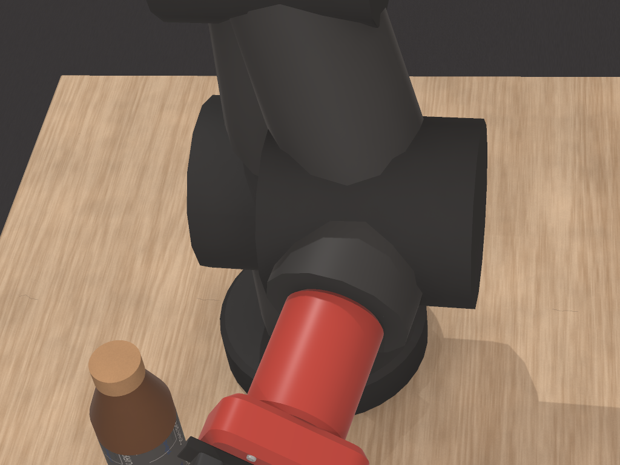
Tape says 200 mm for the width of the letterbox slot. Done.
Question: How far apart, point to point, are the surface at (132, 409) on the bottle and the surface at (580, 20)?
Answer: 1478 mm

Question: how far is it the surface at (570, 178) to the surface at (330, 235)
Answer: 358 mm

